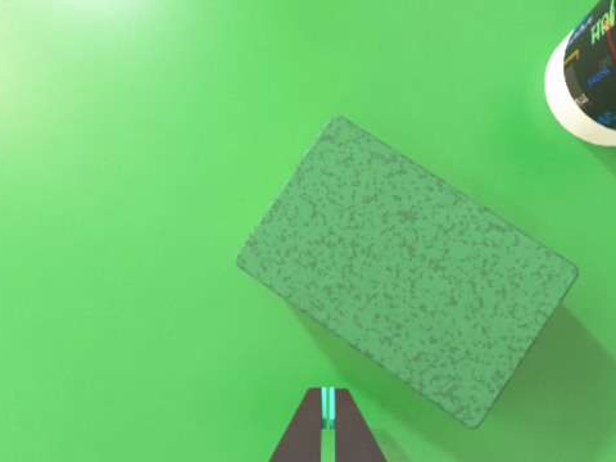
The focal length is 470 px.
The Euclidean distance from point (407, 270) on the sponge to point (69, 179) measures 5.4 inches.
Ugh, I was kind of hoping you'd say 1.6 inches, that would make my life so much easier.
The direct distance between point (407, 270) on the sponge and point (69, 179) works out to 5.4 inches.
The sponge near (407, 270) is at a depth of 5.3 inches.
